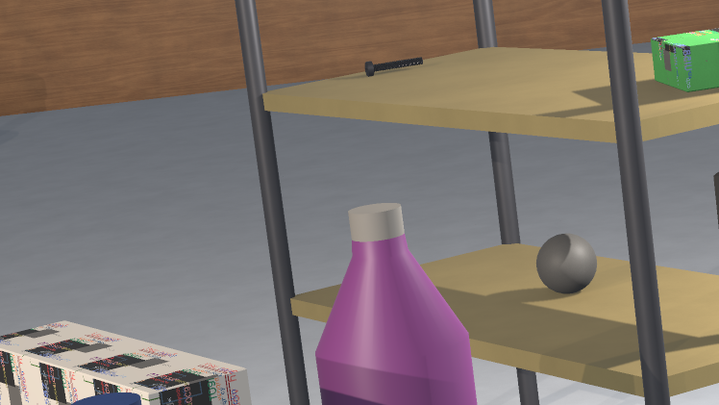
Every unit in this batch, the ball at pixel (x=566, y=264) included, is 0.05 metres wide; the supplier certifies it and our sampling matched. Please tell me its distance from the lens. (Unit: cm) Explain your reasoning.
Real span = 5.0 cm, as given
Edges: (536, 264), (596, 264)
Span in the image = 596 − 536 = 60 px
Focal length ≈ 2550 px
Distance from the camera = focal length × real span / span in the image = 2550 × 5.0 / 60 = 212.5 cm
